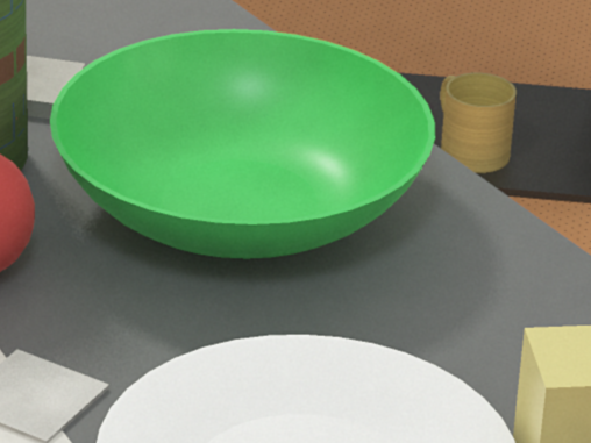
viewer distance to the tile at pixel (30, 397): 1183 millimeters
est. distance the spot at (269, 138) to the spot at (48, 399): 243 millimeters
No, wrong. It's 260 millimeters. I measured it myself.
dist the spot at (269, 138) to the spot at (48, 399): 260 millimeters
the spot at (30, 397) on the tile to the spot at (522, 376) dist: 233 millimeters
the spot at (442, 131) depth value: 3366 millimeters
